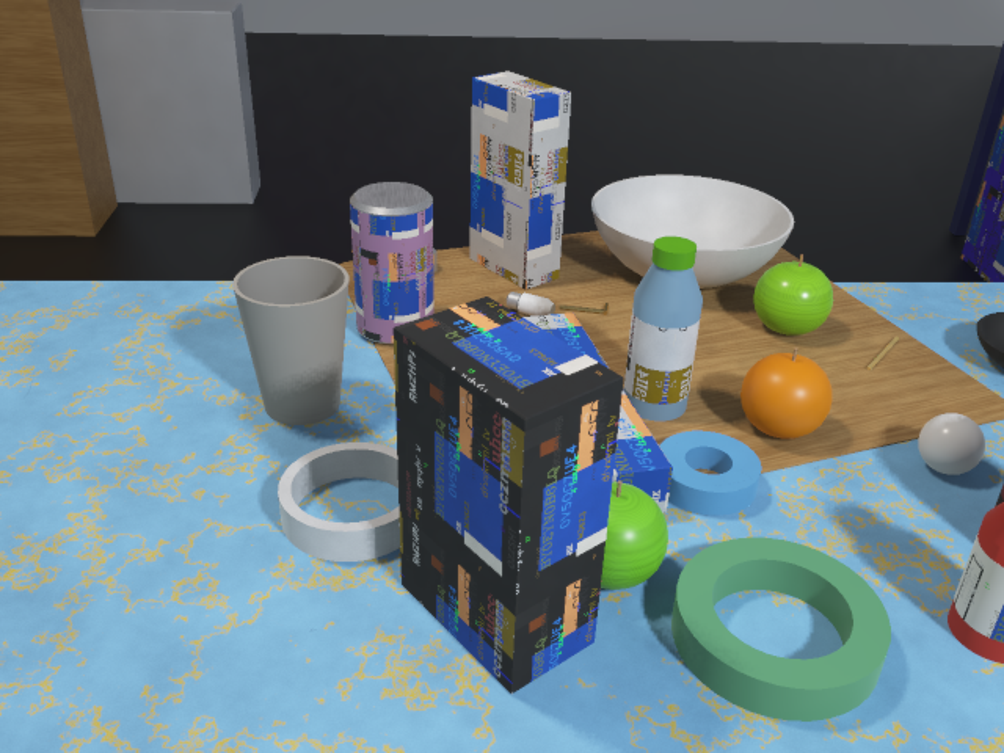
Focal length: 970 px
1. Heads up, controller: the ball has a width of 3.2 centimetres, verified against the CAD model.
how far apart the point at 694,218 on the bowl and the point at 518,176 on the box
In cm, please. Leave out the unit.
17.9
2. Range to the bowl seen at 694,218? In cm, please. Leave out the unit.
77.5
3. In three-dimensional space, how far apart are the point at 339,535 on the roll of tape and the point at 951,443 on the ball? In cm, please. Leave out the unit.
31.7
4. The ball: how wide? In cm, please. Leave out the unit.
3.2
